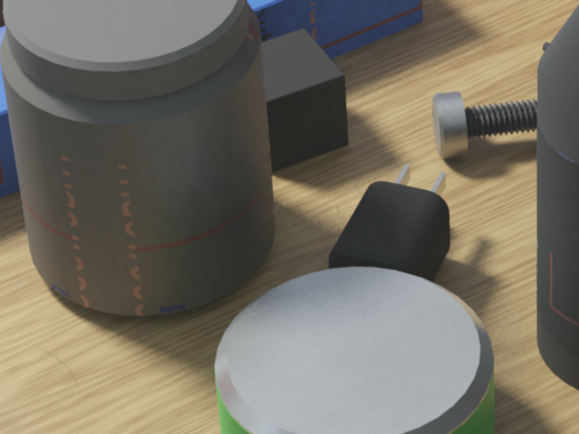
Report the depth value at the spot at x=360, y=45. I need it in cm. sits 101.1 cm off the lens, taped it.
101.1
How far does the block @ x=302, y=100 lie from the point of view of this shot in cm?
94.8
